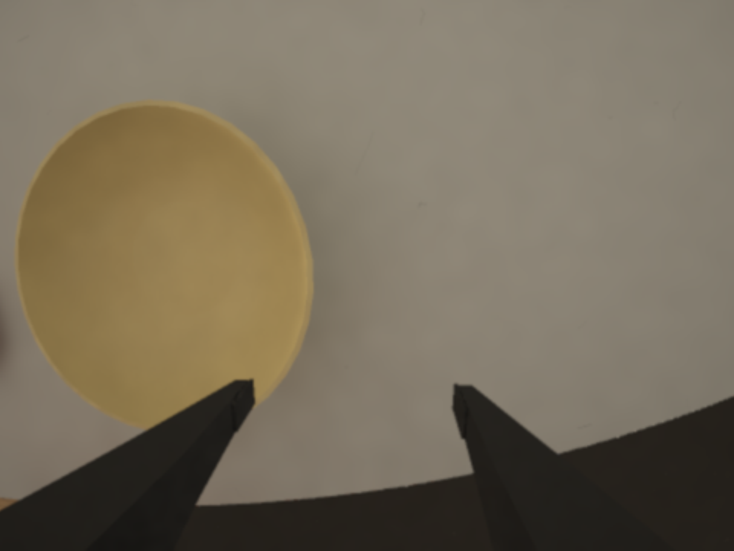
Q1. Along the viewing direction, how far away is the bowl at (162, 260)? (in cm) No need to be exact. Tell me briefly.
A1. 29 cm from the camera.

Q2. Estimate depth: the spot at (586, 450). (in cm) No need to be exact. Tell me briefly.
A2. About 78 cm.

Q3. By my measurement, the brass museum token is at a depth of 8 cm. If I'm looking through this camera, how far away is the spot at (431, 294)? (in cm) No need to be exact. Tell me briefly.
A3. 30 cm from the camera.

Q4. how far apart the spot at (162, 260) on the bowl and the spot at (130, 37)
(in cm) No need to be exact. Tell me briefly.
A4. 16 cm

